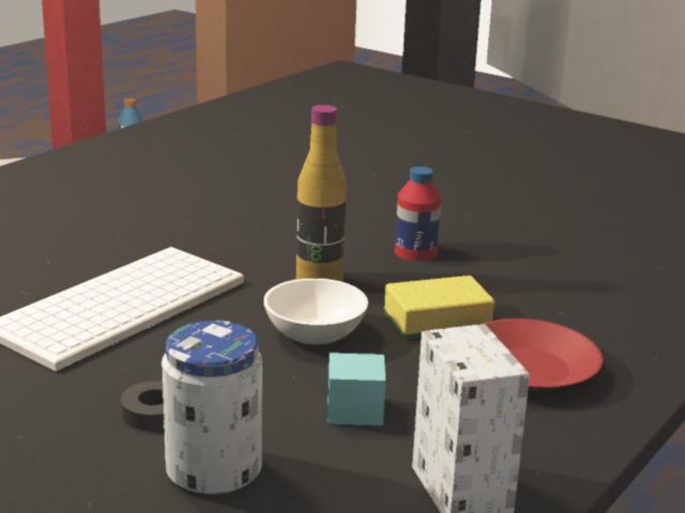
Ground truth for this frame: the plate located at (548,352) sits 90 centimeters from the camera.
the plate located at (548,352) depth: 90 centimeters
